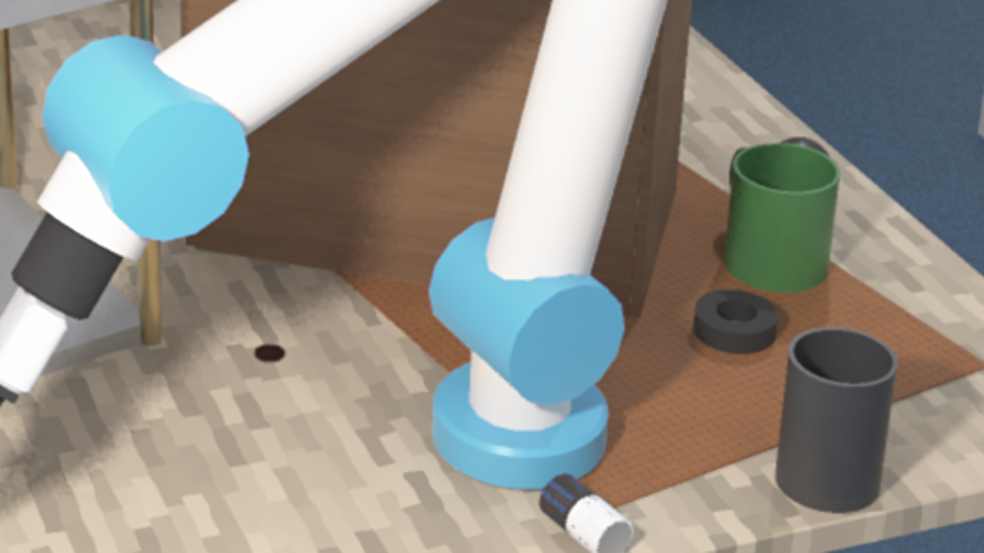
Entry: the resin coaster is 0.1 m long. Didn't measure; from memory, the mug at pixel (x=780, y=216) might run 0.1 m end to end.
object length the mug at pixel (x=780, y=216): 0.13 m
